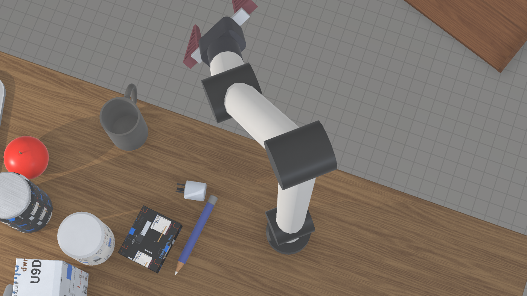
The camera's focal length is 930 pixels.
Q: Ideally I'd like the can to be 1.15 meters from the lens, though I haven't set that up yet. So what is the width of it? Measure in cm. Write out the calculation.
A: Distance: about 144.2 cm
Opposite edges: (73, 258), (99, 219)
Size in pixels = sqrt((99 - 73)^2 + (258 - 219)^2) = 47 px
True size = distance * size in pixels / focal length = 144.2 * 47 / 930 = 7.3 cm
